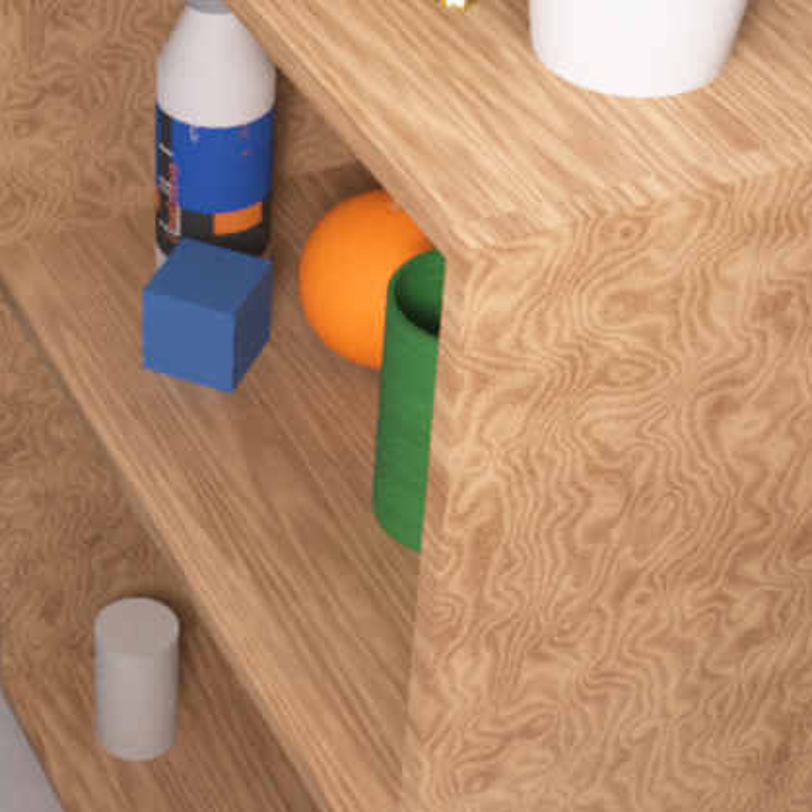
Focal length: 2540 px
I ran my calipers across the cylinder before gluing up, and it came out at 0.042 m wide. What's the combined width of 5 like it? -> 0.21 m
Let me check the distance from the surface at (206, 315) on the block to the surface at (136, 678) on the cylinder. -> ~0.275 m
